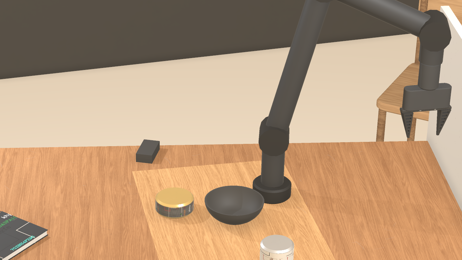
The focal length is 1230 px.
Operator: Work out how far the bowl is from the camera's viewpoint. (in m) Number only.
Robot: 2.7
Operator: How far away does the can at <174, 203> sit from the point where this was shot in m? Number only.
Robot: 2.7
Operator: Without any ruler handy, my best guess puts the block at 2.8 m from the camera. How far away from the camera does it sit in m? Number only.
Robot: 2.9
